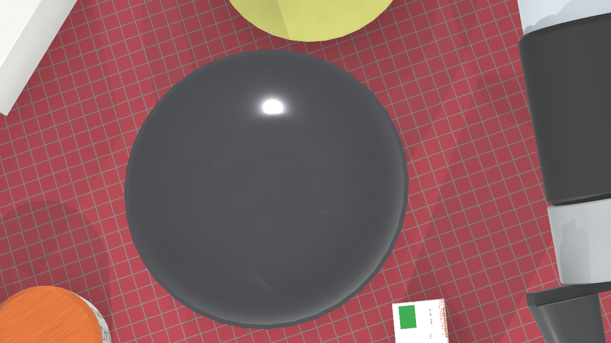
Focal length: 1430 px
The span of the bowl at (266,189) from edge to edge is 19 cm.
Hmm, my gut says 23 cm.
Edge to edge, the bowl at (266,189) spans 19 cm.
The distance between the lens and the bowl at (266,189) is 102 cm.
